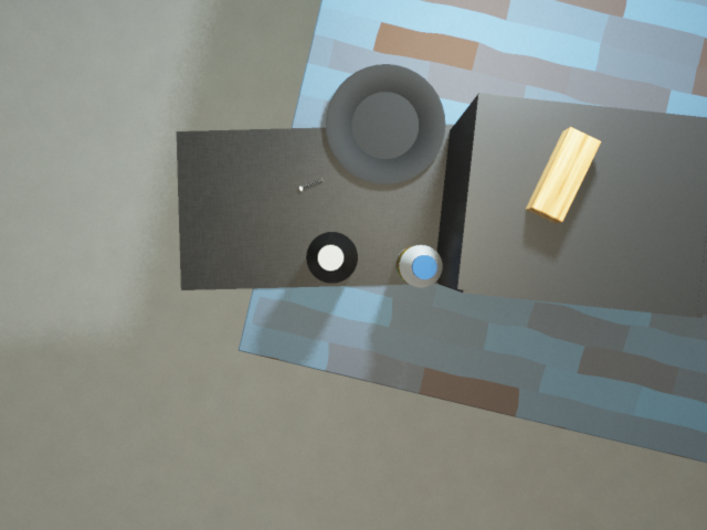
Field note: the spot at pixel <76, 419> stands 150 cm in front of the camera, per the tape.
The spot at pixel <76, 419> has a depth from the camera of 150 cm.
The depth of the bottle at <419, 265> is 67 cm.
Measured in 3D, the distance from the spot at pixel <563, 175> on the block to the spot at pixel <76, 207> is 118 cm.
